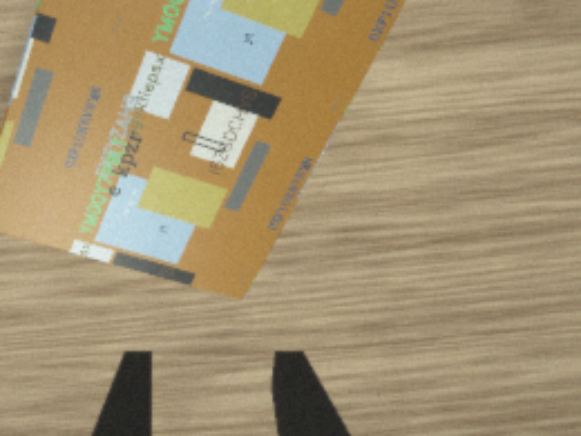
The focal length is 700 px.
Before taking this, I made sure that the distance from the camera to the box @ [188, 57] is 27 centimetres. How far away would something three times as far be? 81 centimetres
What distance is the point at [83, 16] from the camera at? About 25.3 centimetres
